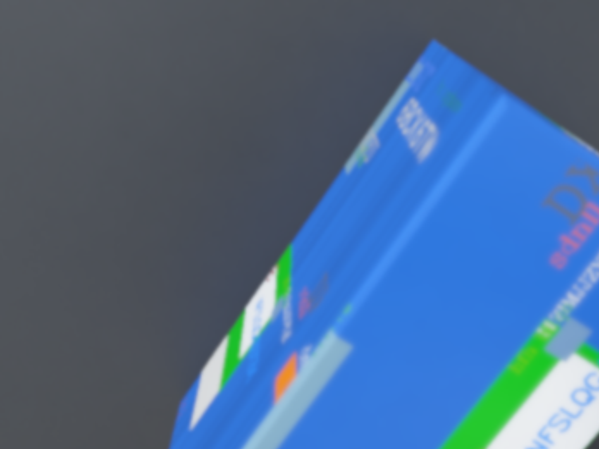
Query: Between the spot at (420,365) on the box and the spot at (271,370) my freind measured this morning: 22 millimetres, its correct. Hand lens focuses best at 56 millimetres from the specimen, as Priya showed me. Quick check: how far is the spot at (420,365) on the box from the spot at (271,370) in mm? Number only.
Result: 22
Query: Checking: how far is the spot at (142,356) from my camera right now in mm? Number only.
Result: 151
